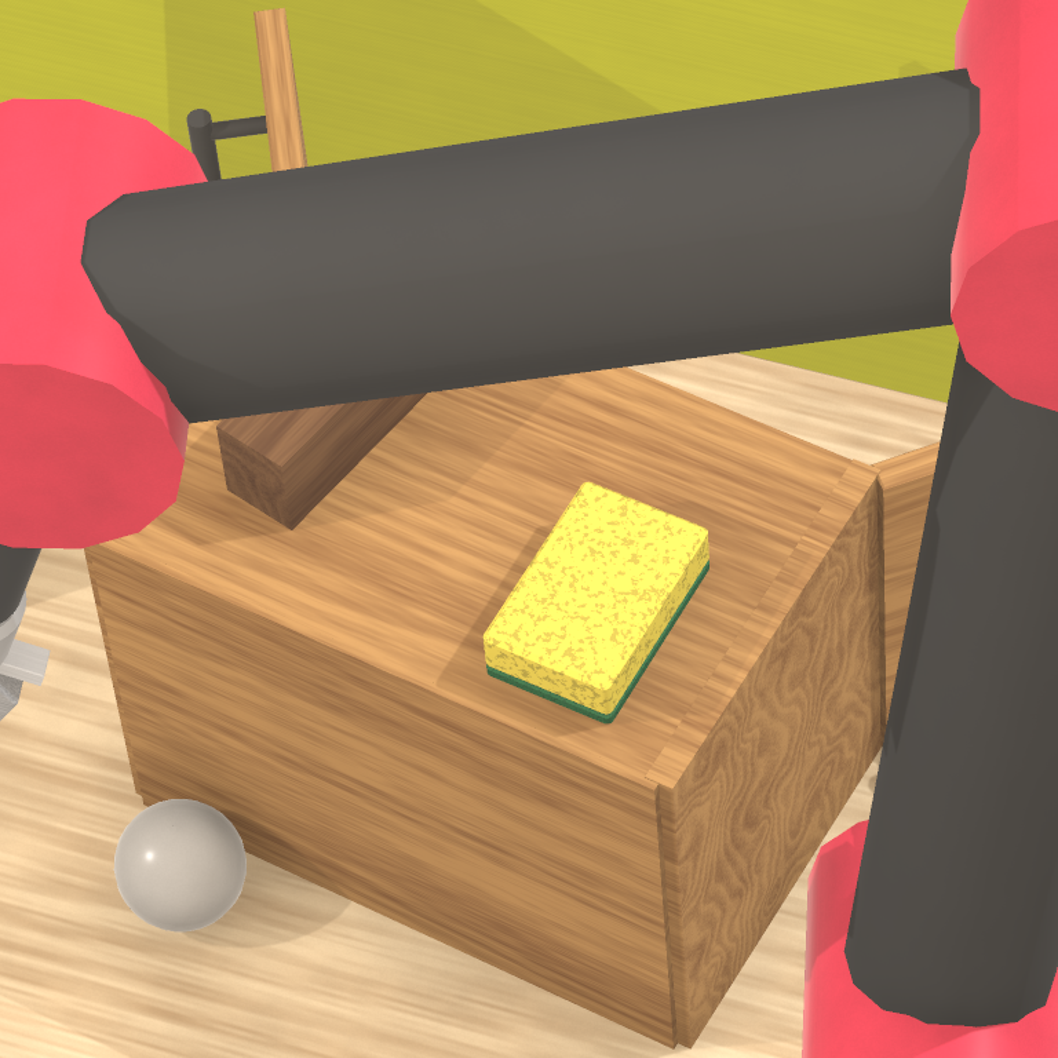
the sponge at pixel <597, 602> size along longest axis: 0.09 m.
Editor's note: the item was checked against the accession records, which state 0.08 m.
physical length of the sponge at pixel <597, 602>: 0.08 m.
